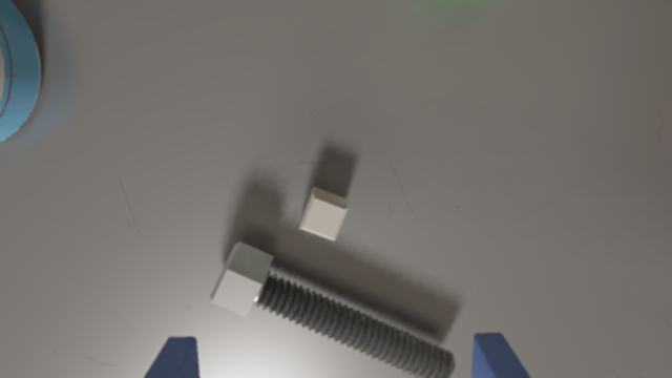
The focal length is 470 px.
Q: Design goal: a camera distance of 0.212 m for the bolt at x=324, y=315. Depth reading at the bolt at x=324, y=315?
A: 0.236 m
